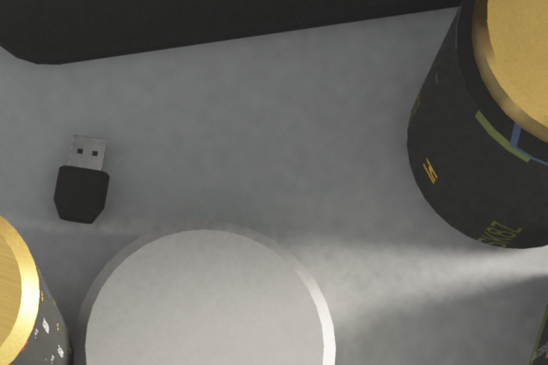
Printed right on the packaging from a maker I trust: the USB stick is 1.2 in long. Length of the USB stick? 1.2 in
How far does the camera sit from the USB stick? Roughly 21.3 in
